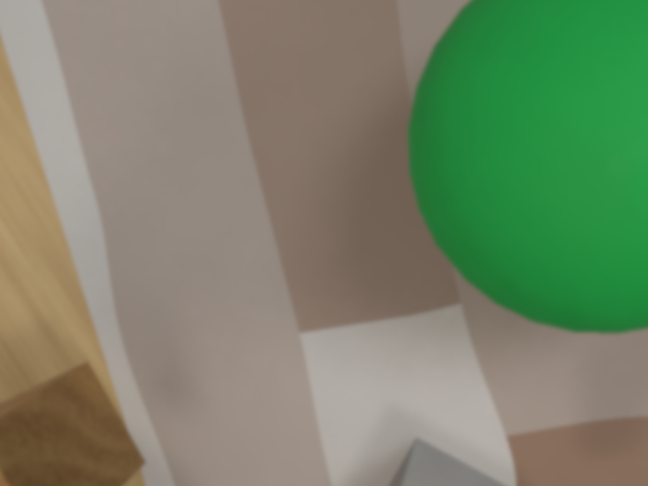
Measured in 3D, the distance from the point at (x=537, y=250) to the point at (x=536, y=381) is 8 cm.
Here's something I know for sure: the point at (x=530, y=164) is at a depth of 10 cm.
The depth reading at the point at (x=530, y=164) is 10 cm.
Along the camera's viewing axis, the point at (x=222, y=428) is 20 cm out.
